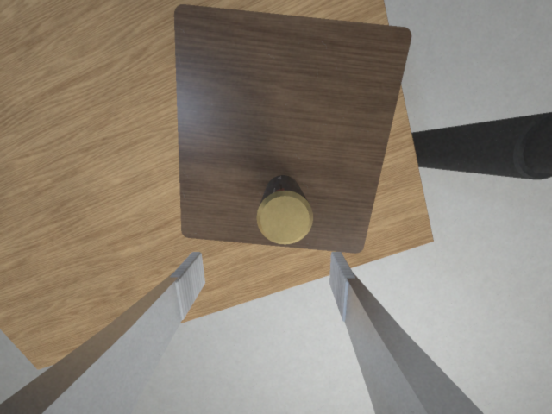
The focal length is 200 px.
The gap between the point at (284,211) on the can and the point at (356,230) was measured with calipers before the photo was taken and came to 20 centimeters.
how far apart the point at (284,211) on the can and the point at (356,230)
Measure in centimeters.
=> 20
